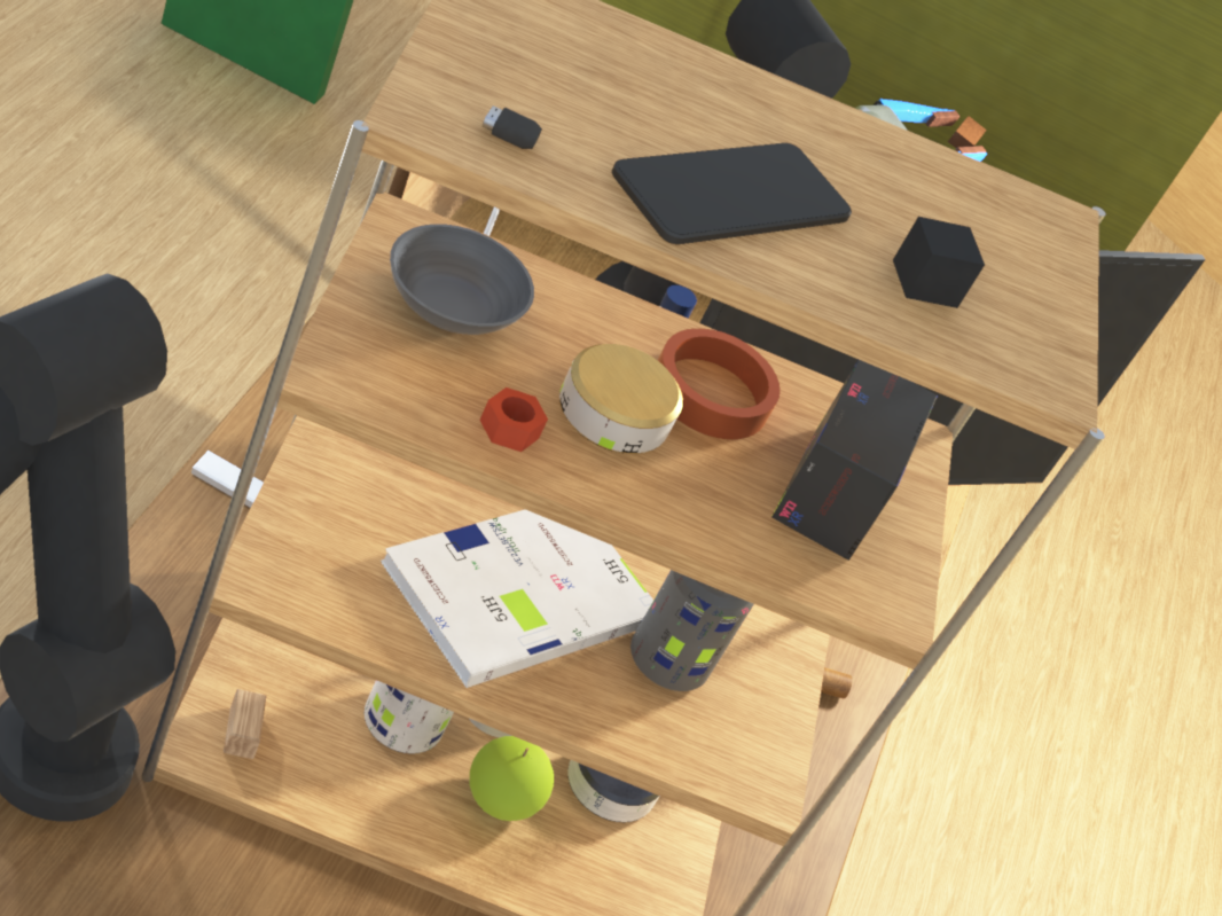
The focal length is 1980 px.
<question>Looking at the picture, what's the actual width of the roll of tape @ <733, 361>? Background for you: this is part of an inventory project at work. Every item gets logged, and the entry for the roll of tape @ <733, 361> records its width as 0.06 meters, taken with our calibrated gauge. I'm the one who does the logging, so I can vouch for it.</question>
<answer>0.06 meters, going by the figure you gave.</answer>
